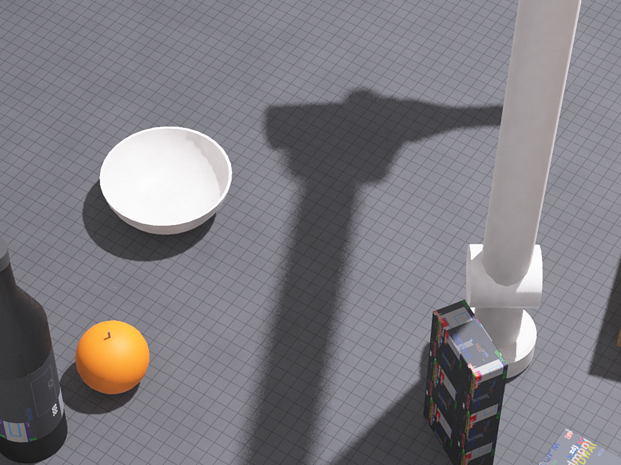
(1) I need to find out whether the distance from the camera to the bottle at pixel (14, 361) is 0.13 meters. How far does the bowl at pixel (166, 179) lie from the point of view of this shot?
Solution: 2.05 meters
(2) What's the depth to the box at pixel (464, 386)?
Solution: 1.7 meters
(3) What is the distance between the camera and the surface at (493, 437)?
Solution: 1.77 meters
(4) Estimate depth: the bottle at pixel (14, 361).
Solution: 1.68 meters
